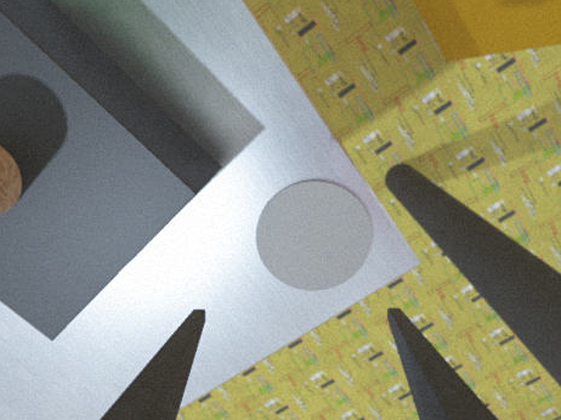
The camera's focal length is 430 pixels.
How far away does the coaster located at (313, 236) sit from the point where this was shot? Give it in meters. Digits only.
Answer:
0.326
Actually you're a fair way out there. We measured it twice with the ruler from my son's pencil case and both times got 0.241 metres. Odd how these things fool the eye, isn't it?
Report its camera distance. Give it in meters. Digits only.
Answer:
0.241
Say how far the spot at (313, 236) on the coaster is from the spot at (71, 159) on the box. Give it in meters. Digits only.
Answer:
0.128
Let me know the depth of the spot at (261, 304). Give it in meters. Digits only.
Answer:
0.258
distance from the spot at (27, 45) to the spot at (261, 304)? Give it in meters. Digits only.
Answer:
0.174
